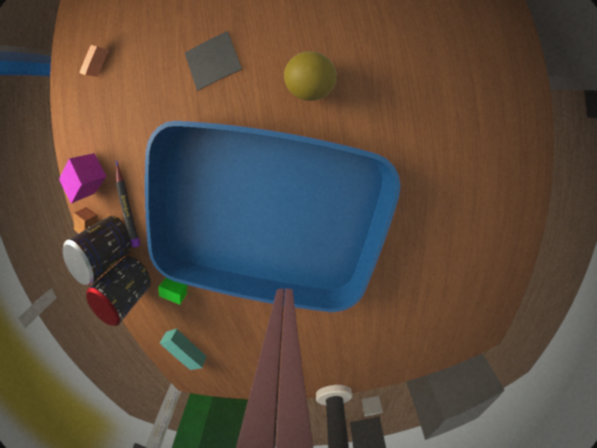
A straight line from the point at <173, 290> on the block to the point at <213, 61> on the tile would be 13.3 inches long.
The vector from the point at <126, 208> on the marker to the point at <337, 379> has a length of 21.4 inches.
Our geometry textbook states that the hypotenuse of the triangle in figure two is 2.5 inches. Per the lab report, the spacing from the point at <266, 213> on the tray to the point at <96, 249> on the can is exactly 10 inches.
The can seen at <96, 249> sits 9.1 inches from the camera.
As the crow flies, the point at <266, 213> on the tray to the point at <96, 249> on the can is 10 inches.
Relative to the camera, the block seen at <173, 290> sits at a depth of 12.6 inches.
